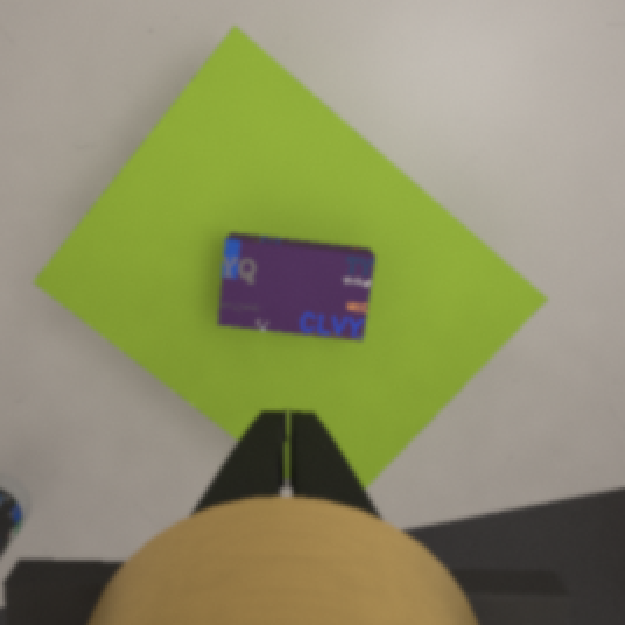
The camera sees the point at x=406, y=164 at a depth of 0.37m.
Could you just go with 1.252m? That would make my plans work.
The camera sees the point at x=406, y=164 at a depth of 0.37m.
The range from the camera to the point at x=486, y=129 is 0.365m.
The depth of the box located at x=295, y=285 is 0.295m.
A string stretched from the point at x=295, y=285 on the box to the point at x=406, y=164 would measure 0.141m.
